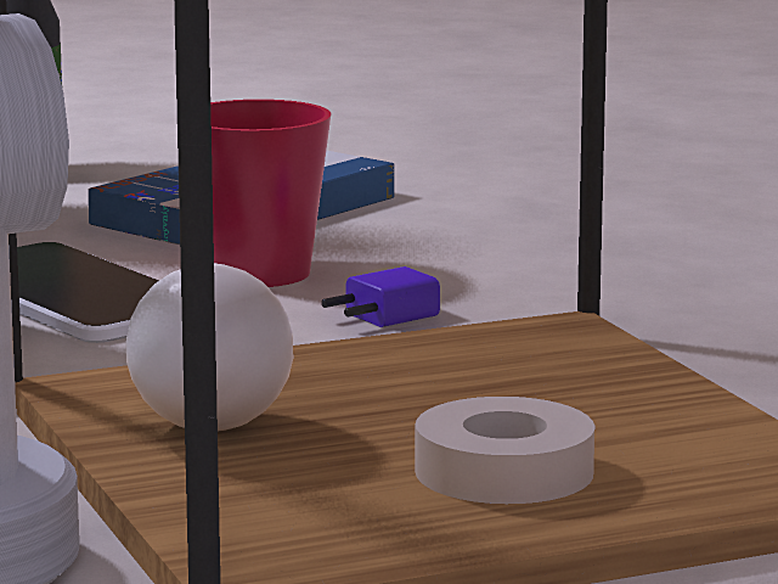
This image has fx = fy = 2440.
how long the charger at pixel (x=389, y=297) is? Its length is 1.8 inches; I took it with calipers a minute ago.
1.8 inches
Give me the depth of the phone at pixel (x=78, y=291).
46.6 inches
